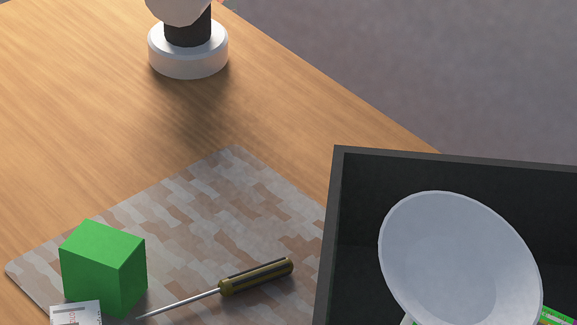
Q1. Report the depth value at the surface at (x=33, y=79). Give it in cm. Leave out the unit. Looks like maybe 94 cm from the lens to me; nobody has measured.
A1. 137.6

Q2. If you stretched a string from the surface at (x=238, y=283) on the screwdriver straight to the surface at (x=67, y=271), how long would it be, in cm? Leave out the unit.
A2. 15.7

